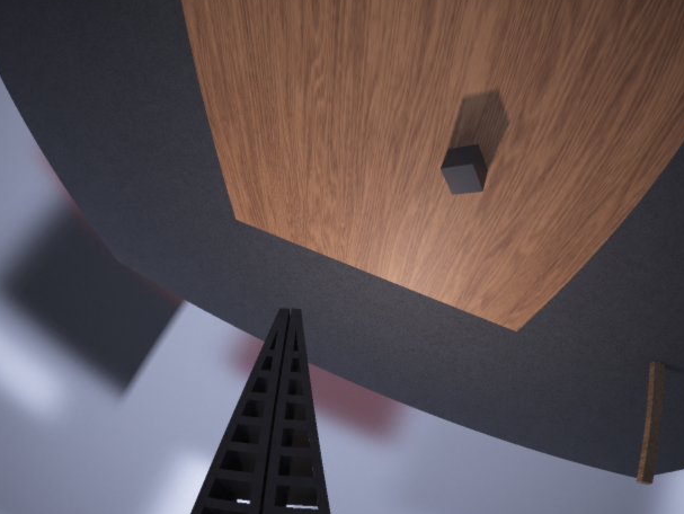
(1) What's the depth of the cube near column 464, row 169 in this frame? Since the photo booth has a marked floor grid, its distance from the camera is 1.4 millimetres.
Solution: I think there's been a mix-up: it looks like 353 millimetres, not 1.4 millimetres.
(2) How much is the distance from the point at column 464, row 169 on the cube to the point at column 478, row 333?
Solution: Roughly 2247 millimetres.
